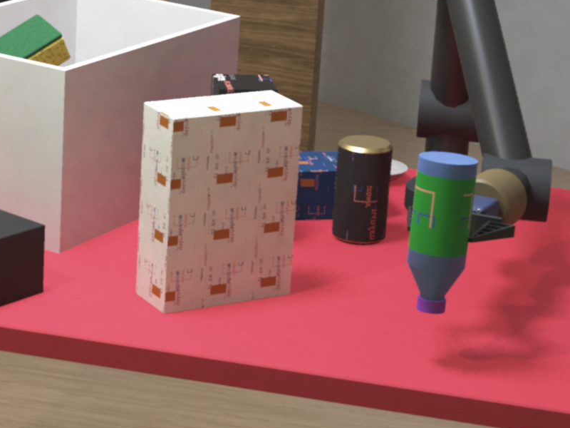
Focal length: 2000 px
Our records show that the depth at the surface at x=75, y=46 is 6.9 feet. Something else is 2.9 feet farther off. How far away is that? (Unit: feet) 9.8
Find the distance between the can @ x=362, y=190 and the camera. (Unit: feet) 6.1
